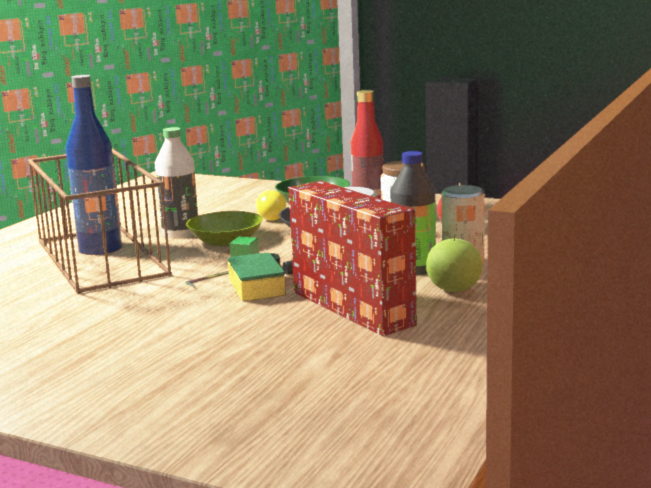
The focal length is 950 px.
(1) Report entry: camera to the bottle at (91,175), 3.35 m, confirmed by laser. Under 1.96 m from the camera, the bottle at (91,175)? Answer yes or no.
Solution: No
